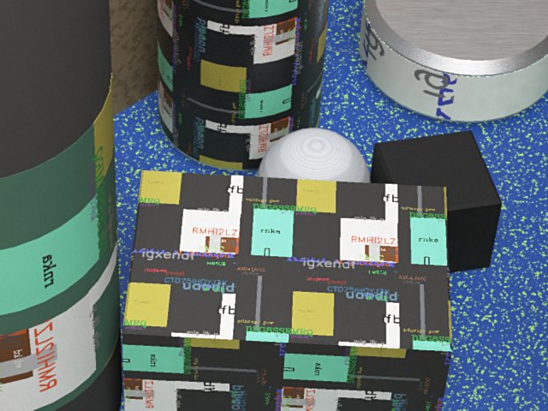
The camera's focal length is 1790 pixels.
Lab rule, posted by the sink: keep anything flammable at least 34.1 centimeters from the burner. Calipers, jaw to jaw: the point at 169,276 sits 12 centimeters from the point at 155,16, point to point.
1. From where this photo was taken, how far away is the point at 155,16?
55.4 centimeters
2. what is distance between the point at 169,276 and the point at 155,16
12 centimeters
